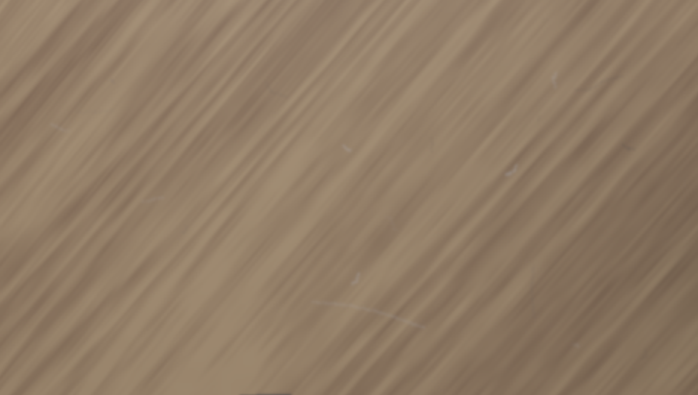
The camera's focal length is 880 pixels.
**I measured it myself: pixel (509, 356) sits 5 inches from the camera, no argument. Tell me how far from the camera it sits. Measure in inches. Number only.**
5

